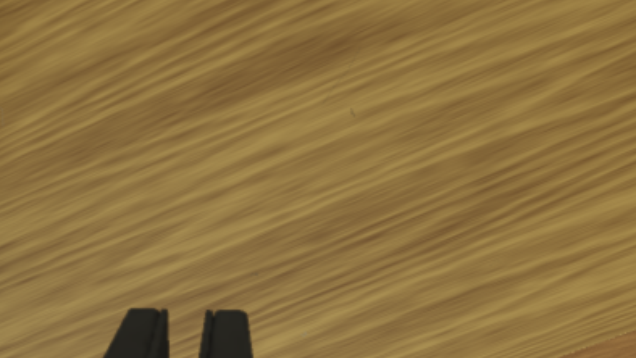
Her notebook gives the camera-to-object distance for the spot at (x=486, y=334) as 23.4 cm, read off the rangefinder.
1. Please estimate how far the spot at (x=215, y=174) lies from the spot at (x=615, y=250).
11.8 cm
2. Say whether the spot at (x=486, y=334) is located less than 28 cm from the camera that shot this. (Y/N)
Y
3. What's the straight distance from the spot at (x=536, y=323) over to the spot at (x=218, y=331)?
18.1 cm
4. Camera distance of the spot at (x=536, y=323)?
23.3 cm
